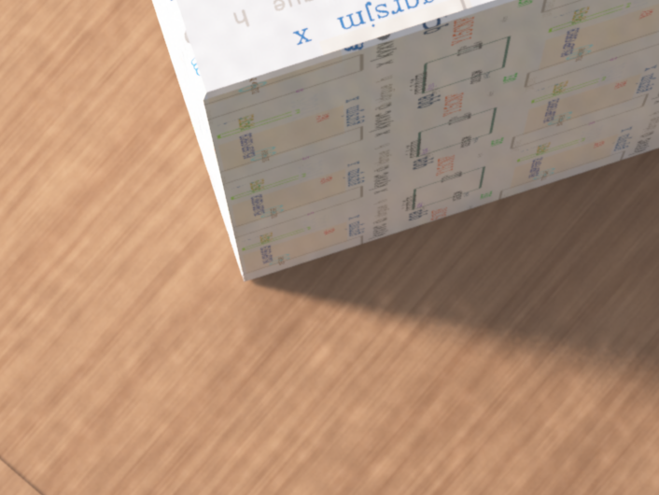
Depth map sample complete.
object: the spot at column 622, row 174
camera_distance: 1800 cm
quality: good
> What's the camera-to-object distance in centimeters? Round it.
1800 cm can't be right. It looks like about 65 cm.
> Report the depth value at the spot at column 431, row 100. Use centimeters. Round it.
Roughly 53 cm.
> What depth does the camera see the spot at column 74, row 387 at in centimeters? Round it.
Roughly 65 cm.
